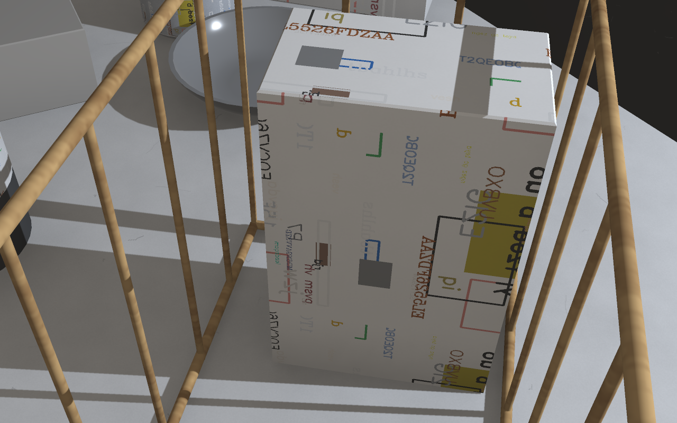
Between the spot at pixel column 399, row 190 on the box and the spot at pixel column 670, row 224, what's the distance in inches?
Roughly 9.3 inches.
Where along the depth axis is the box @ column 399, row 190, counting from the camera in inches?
Roughly 10.7 inches.
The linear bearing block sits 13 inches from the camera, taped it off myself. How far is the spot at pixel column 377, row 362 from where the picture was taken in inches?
Roughly 13.6 inches.
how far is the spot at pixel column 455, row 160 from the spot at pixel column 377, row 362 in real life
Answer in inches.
Roughly 4.9 inches.
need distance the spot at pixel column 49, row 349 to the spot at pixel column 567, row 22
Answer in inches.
Roughly 30.8 inches.
